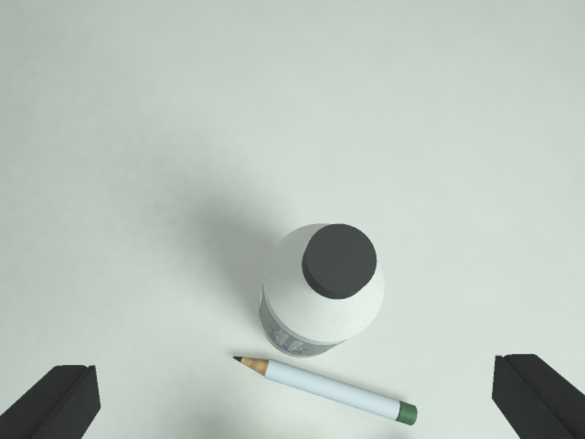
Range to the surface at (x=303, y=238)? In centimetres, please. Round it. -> 22 cm
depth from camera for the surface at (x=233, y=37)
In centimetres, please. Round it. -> 38 cm
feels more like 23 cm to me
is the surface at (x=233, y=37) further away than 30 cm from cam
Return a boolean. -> True
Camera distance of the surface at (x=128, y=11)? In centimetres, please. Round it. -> 38 cm
